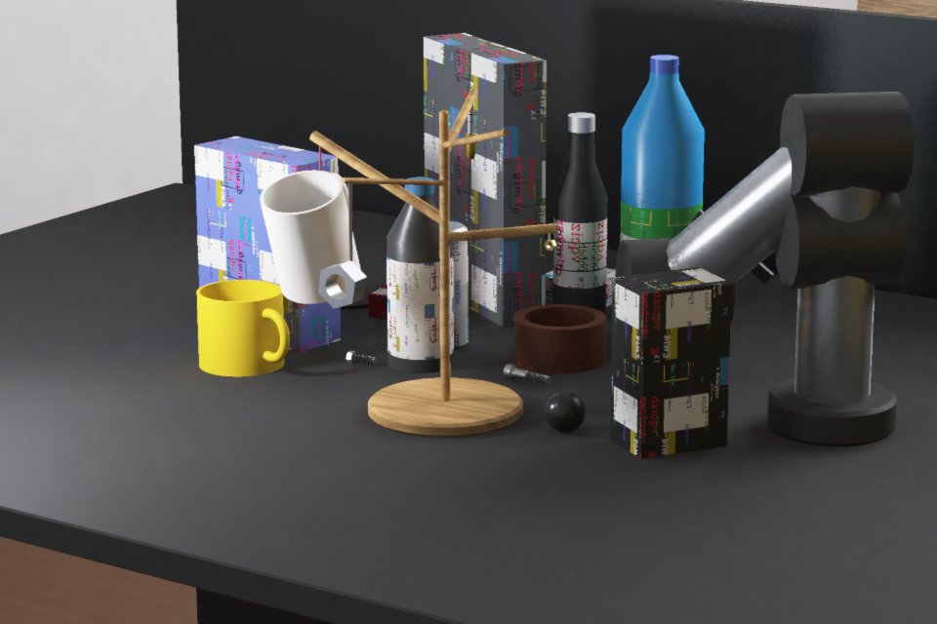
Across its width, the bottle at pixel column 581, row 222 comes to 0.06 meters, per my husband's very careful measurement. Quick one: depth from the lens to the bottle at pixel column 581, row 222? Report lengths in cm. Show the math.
True span = 6.0 cm (given)
Opposite edges: (553, 214), (606, 214)
Apparent span = 606 - 553 = 53 px
Focal length ~ 2480 px
Distance from the camera = focal length * true span / apparent span = 2480 * 6.0 / 53 = 280.8 cm
